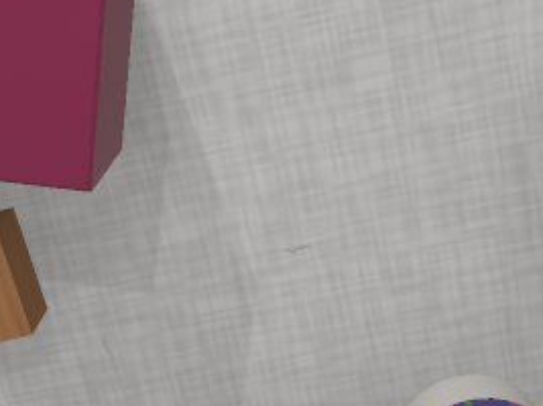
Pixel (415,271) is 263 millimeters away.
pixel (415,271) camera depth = 263 millimeters
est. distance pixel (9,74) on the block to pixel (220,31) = 71 millimeters
